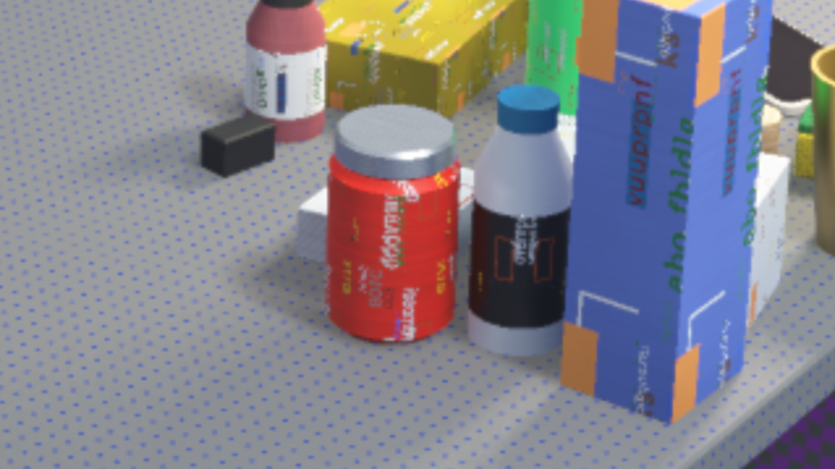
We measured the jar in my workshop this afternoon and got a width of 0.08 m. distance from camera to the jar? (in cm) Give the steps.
Physical size ≈ 8.0 cm (given)
Endpoints: (329, 223), (457, 227)
Size in pixels = √((457 - 329)² + (227 - 223)²) = 128 px
Focal length ≈ 3240 px
Depth = focal length × physical size / size in pixels = 3240 × 8.0 / 128 = 202.5 cm
